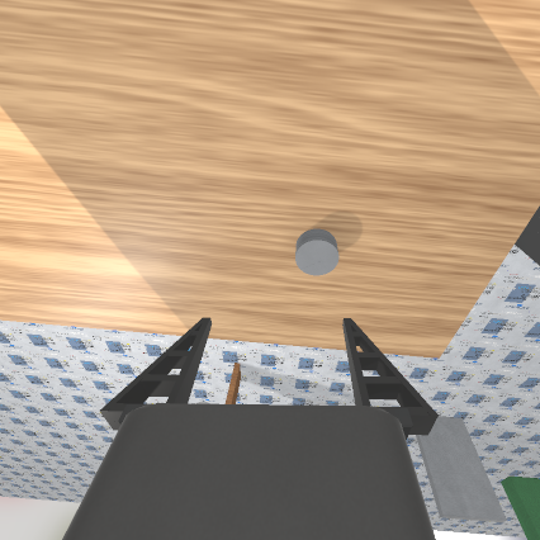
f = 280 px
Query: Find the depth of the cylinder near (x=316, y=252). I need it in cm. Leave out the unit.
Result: 24.4
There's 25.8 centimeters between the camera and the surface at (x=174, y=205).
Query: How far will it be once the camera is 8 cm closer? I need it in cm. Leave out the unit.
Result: 17.8
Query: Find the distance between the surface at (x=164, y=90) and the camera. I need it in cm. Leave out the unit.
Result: 20.1
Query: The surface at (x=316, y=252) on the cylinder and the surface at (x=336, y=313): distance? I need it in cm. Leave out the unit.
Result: 10.6
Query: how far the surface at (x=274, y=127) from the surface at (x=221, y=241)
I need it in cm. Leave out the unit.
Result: 11.8
